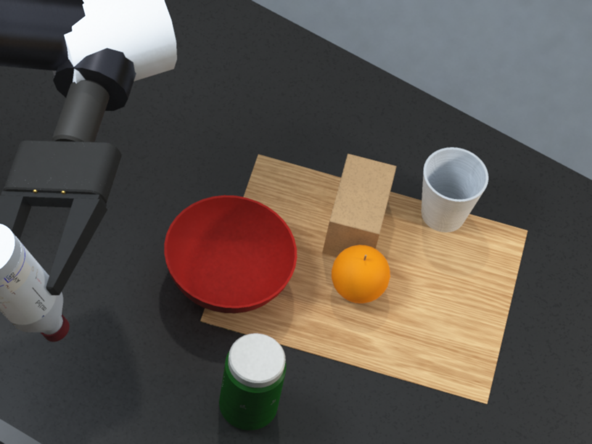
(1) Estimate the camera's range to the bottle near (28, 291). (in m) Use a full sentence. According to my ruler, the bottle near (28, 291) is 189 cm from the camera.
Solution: The bottle near (28, 291) is at a depth of 1.89 metres.
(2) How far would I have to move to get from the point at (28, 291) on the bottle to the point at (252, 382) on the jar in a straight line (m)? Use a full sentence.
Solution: The distance from the point at (28, 291) on the bottle to the point at (252, 382) on the jar is 0.35 metres.
